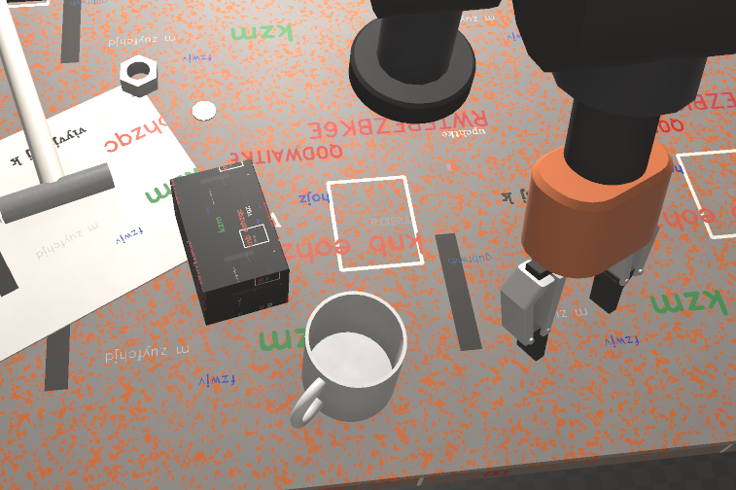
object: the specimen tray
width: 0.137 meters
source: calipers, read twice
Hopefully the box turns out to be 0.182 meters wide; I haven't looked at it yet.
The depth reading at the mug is 0.843 meters.
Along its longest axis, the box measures 0.136 meters.
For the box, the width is 0.082 meters.
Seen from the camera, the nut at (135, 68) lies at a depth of 1.02 meters.
